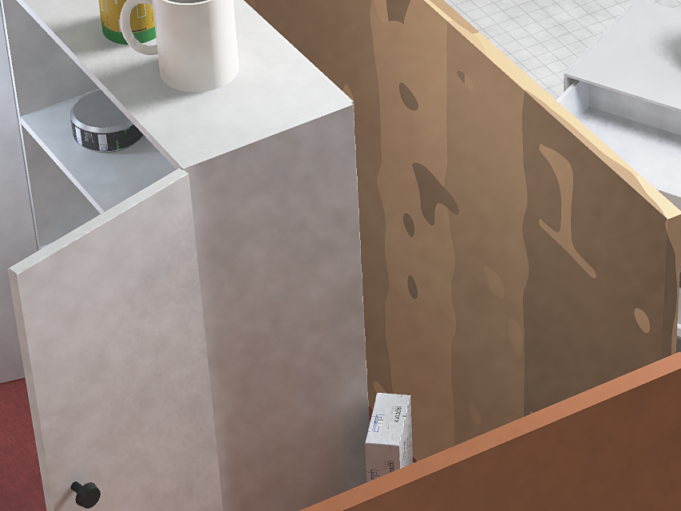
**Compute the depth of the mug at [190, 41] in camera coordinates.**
~258 centimeters.

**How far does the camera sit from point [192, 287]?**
~259 centimeters.

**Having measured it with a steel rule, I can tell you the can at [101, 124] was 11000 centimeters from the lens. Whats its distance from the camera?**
That 11000 centimeters doesn't fit this picture. I'd estimate 286 centimeters.

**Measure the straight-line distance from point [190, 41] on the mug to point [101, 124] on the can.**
~31 centimeters.

